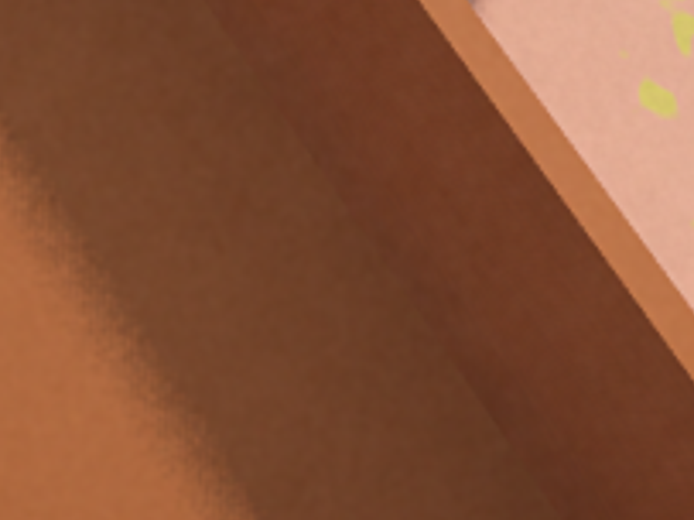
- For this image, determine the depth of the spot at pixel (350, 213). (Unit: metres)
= 0.16
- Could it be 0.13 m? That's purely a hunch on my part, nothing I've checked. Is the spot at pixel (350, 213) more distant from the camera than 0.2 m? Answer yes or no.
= no
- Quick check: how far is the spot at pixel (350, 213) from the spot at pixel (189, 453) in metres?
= 0.03
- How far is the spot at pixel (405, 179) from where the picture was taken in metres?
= 0.14
